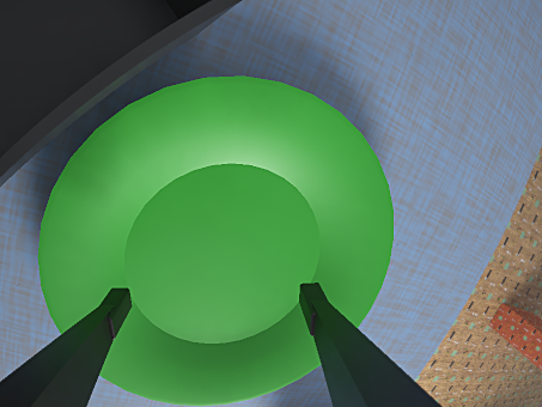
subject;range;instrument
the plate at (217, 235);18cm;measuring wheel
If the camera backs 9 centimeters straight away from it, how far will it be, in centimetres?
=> 27
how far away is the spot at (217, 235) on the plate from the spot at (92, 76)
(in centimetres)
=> 9.4
